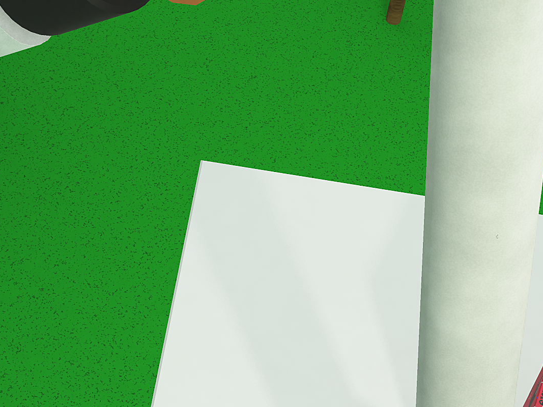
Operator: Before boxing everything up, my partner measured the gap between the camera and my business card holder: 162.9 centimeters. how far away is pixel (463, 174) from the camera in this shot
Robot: roughly 51 centimeters
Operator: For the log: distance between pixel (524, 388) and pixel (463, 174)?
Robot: roughly 54 centimeters
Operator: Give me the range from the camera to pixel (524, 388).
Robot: roughly 101.1 centimeters
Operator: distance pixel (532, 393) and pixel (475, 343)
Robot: roughly 29.5 centimeters
